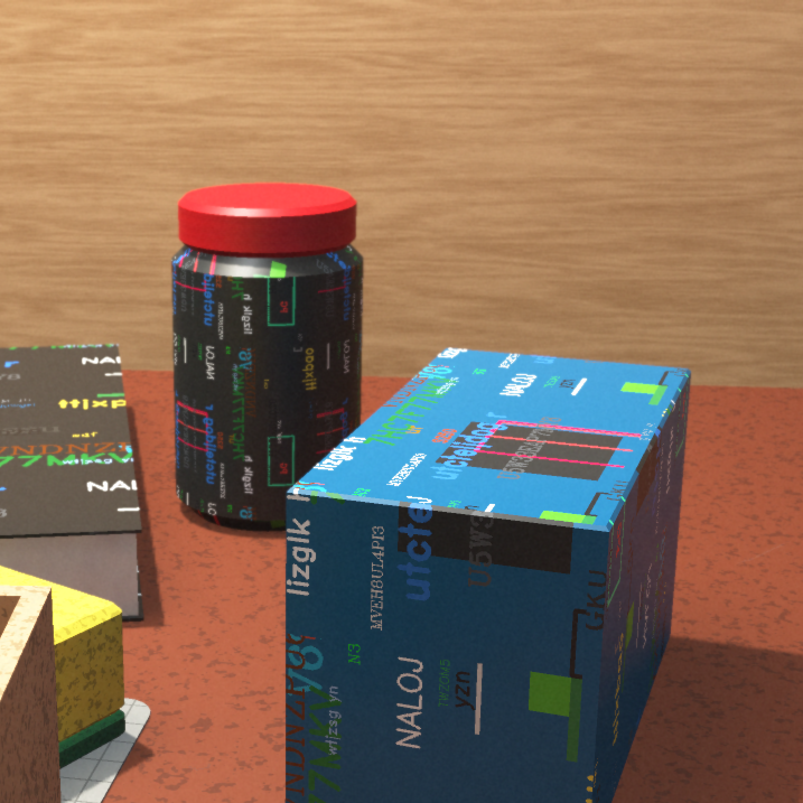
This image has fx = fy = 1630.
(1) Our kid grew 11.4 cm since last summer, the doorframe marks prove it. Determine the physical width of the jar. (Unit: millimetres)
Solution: 59 millimeters.
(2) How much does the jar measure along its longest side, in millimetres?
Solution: 110 millimeters.
